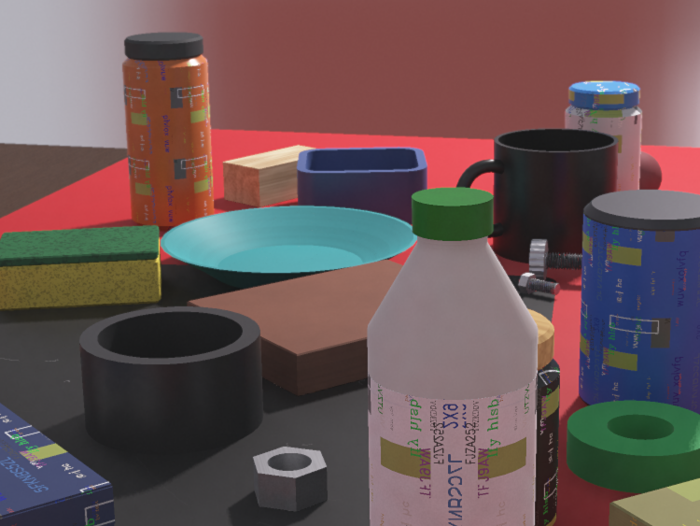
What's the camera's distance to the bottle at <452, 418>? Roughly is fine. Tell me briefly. Maybe 52 centimetres.
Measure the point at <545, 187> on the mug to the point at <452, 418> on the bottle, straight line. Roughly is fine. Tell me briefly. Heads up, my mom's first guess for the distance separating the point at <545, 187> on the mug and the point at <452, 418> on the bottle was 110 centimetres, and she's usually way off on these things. Roughly 53 centimetres.
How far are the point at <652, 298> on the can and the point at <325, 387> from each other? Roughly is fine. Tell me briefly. I get 19 centimetres.
